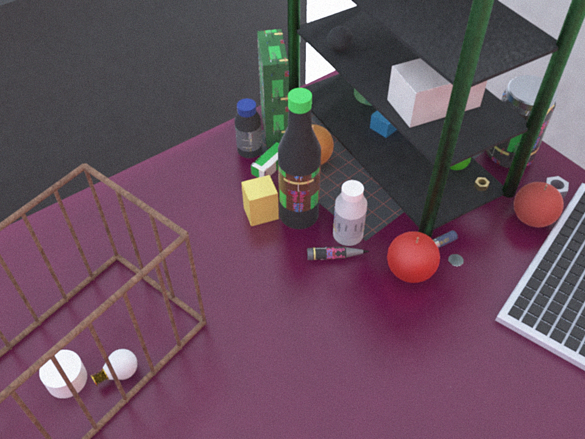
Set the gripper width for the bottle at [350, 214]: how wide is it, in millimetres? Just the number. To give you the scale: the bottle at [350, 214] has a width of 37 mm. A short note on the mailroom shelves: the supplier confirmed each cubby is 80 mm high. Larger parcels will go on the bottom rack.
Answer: 37
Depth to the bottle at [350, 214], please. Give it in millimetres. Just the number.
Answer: 740
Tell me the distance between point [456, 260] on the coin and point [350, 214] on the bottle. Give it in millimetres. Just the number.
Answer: 144
